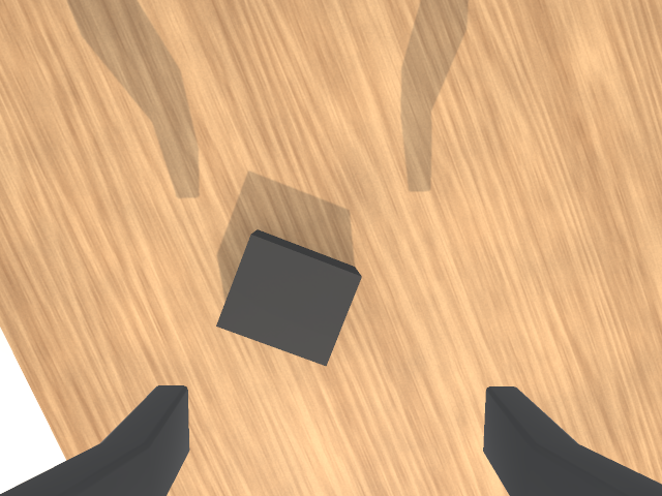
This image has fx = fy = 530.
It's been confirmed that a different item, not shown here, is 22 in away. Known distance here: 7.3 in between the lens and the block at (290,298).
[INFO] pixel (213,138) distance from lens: 8 in
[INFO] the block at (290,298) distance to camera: 7.3 in
